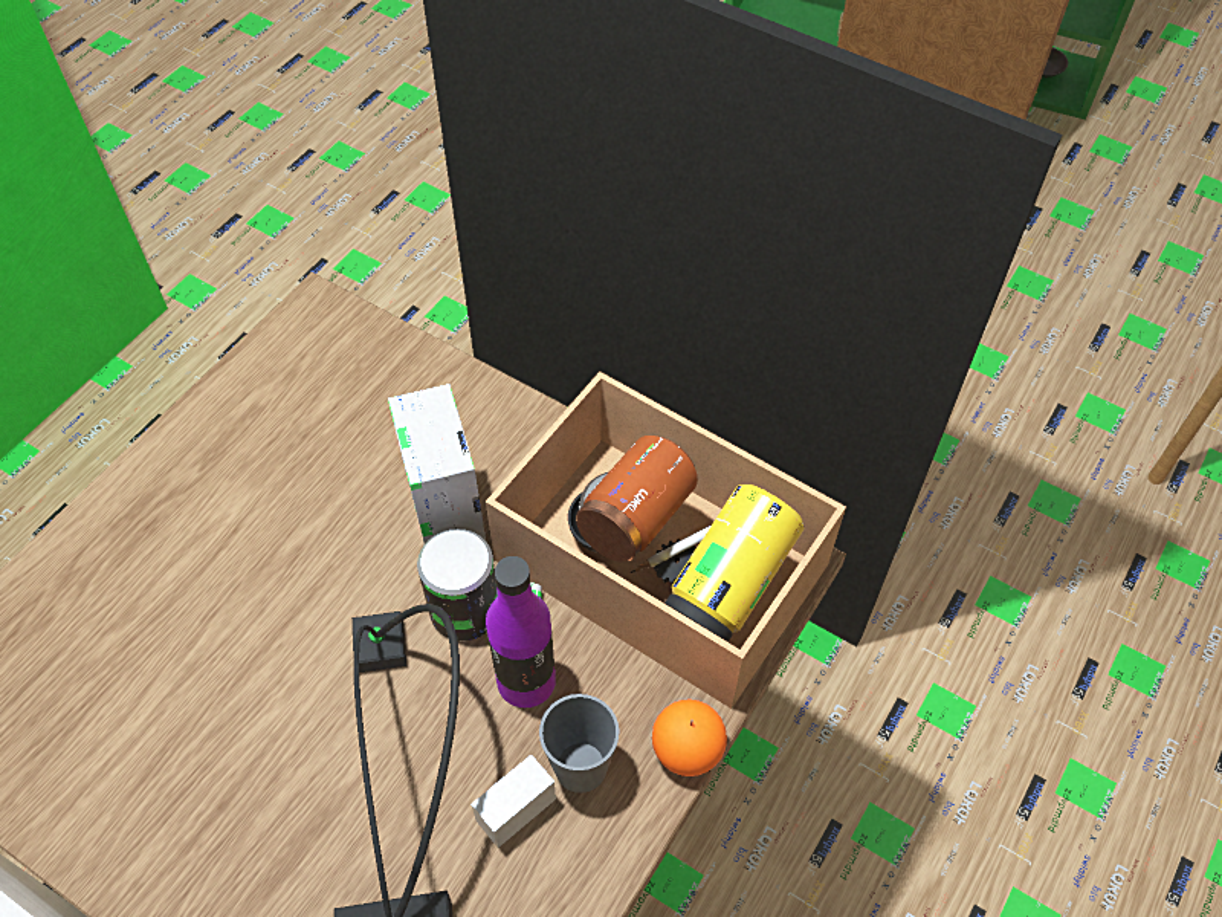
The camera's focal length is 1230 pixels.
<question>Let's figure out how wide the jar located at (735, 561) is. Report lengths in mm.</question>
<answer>approx. 74 millimetres</answer>
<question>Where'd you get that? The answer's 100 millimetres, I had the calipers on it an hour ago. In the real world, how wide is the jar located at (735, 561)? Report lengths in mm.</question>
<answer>100 millimetres</answer>
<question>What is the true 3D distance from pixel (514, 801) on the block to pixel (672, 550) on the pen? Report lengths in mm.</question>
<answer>approx. 400 millimetres</answer>
